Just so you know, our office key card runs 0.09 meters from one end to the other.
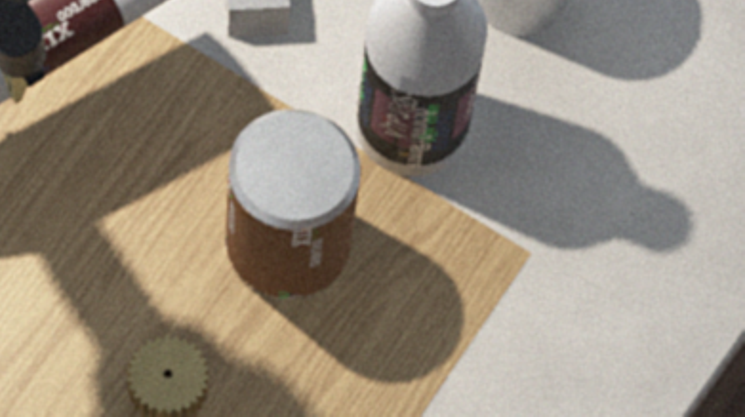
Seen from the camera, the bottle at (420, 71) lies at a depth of 1.82 meters.
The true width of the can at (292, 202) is 0.07 meters.
